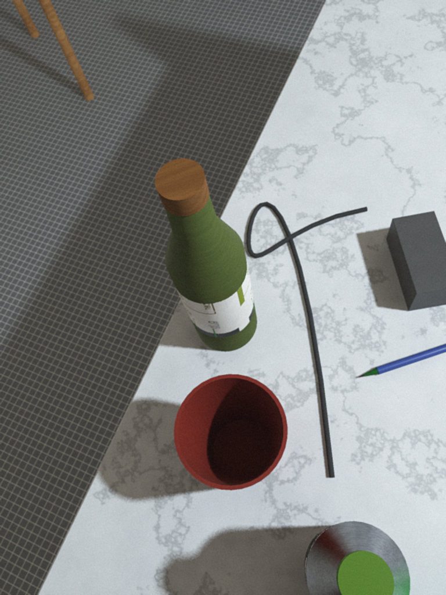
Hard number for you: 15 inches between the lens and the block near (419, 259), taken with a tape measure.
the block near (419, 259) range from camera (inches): 15
